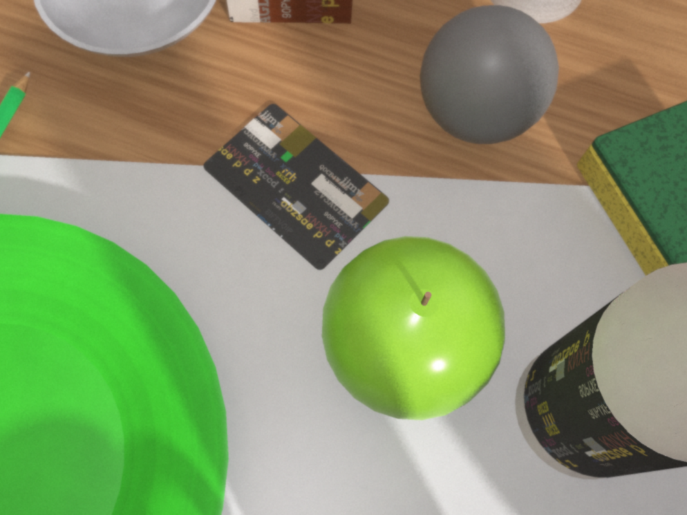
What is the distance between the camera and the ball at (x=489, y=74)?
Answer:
0.323 m
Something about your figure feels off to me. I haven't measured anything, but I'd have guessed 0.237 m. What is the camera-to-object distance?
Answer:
0.323 m
